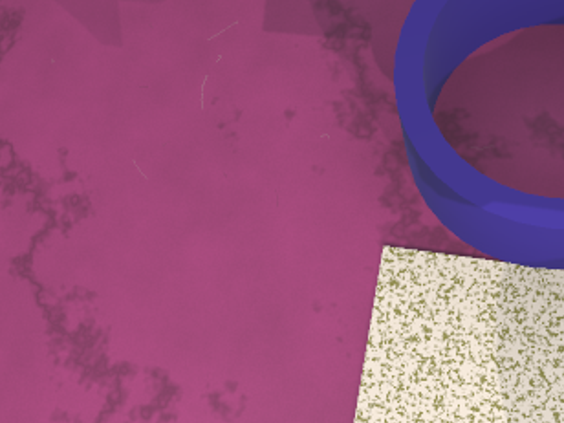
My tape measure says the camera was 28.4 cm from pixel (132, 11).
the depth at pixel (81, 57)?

28.3 cm

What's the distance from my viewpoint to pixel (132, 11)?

28.4 cm

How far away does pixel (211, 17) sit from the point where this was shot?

27.6 cm

